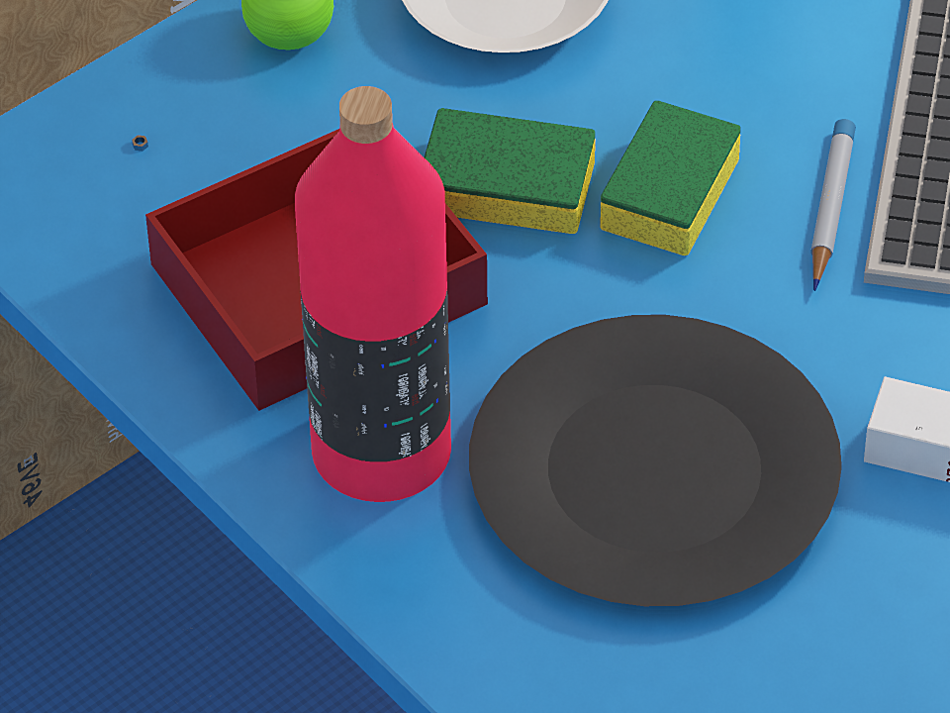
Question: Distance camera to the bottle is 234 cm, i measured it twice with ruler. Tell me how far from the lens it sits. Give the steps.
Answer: Distance ≈ 234.0 cm (as stated)
No estimate is needed, so the answer is 234.0 cm.
